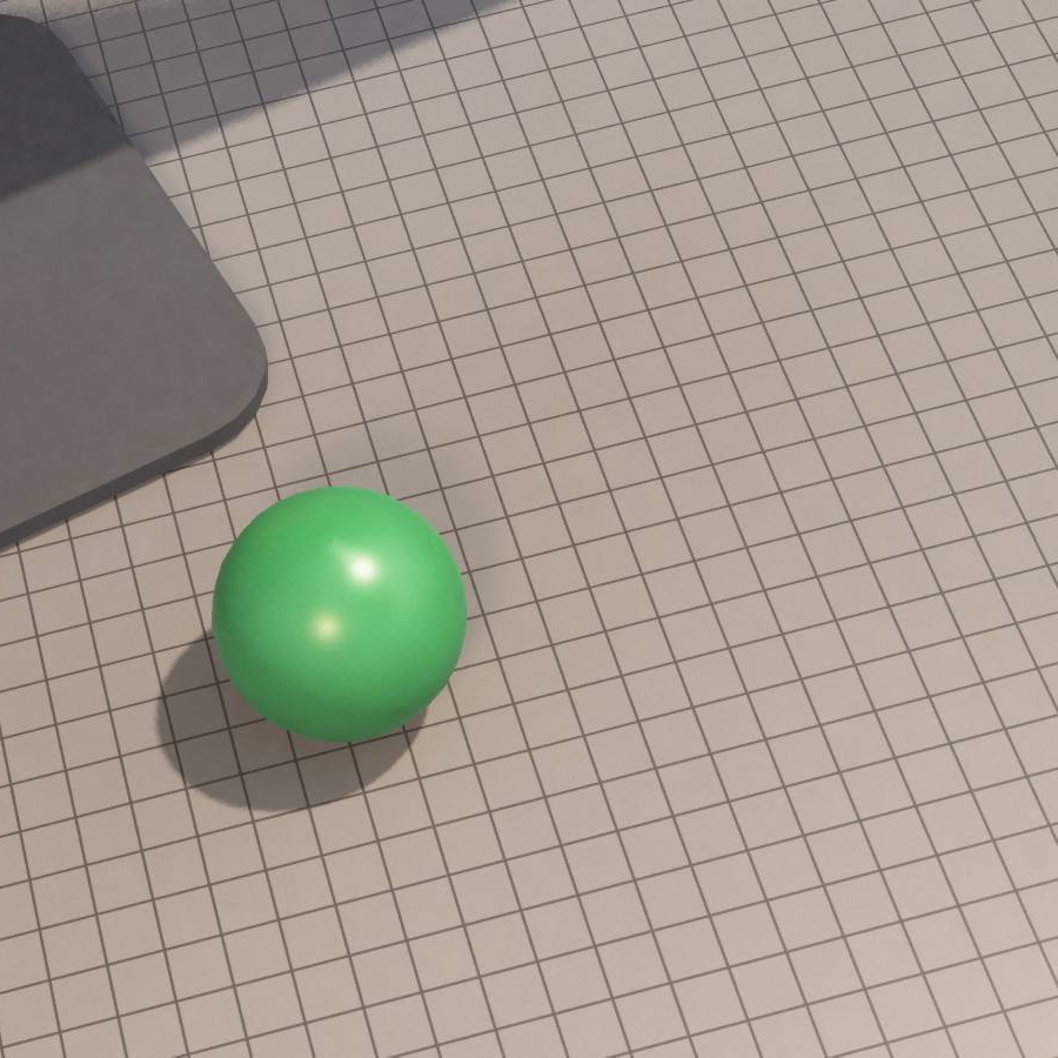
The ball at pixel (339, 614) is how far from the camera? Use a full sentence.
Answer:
The z-distance from the camera to the ball at pixel (339, 614) is 0.582 m.
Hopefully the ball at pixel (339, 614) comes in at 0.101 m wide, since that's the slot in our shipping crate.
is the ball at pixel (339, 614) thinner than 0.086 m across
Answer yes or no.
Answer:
yes
